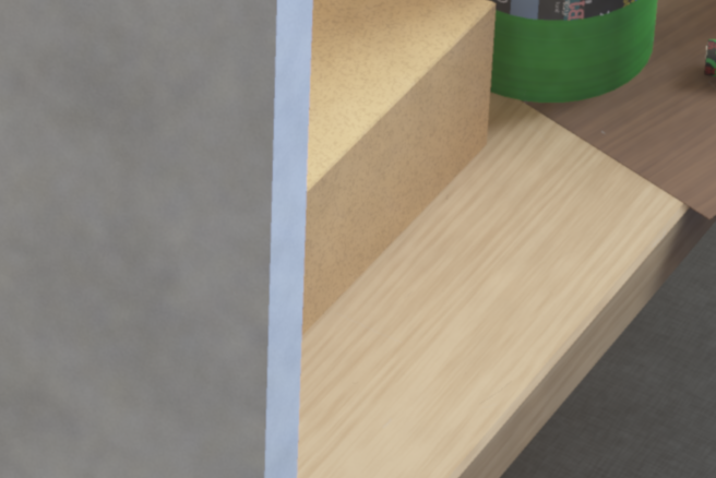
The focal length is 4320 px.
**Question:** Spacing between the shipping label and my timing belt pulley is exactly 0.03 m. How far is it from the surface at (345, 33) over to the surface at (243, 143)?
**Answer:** Taking depth into account, the surface at (345, 33) and the surface at (243, 143) are 0.35 m apart.

